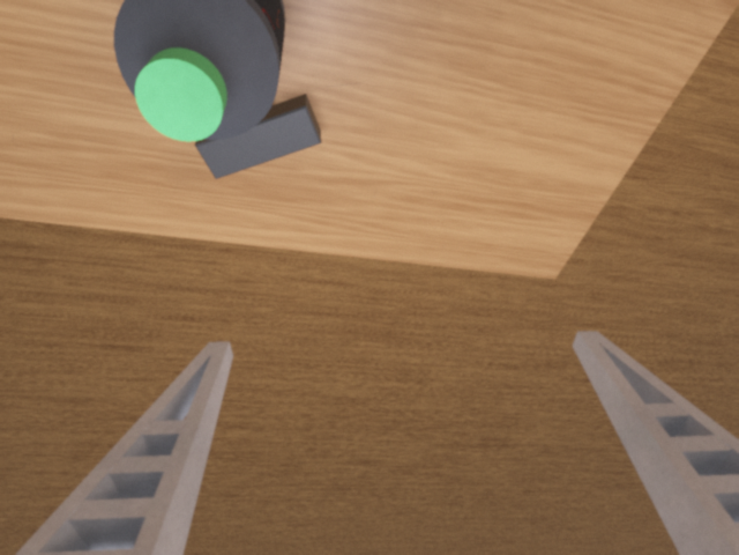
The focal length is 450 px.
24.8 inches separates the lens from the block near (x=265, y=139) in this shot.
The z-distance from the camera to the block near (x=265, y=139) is 24.8 inches.
